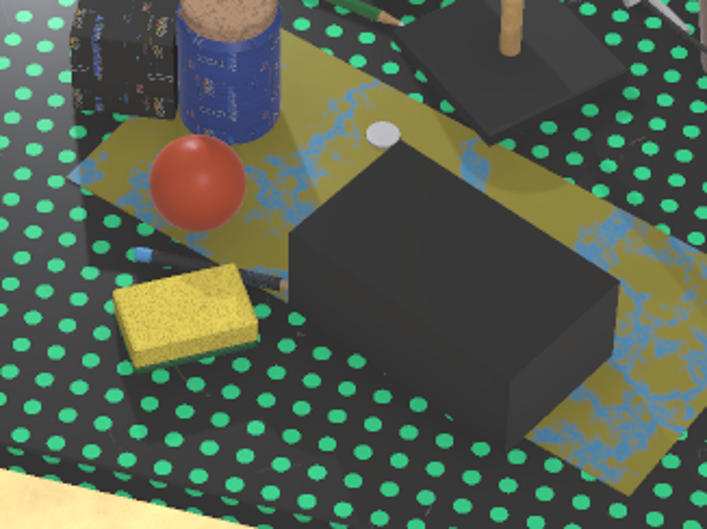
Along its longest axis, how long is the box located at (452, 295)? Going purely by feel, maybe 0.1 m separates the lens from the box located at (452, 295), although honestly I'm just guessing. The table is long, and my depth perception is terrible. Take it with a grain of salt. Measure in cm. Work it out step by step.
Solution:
Distance from the camera ≈ 256.2 cm
Opposite edges: (322, 204), (582, 381)
Size in pixels = sqrt((582 - 322)^2 + (381 - 204)^2) = 315 px
Focal length ≈ 3890 px
True size = distance from the camera * size in pixels / focal length = 256.2 * 315 / 3890 = 20.7 cm
